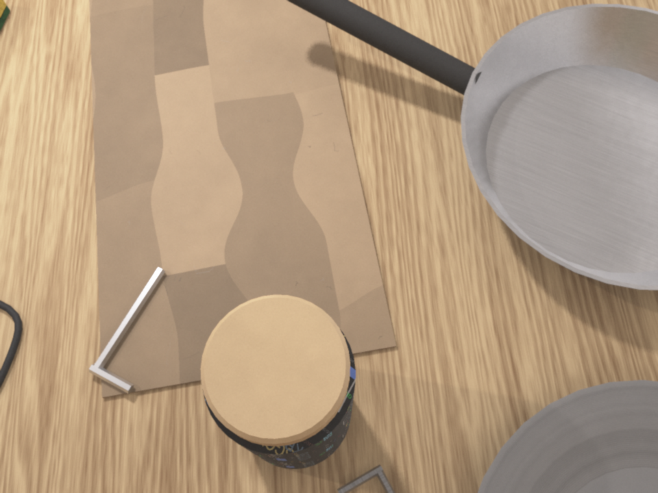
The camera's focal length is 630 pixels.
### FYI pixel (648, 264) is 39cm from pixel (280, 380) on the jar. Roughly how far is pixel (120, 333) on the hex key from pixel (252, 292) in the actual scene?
12cm

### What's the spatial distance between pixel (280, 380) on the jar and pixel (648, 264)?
39cm

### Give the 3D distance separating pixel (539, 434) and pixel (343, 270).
21.4cm

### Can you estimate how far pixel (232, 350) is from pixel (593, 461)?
32.4cm

